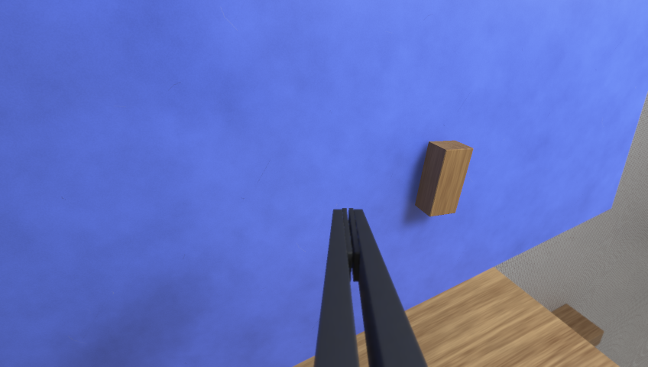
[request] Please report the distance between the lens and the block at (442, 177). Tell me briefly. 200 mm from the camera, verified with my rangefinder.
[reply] 200 mm, as you mentioned.
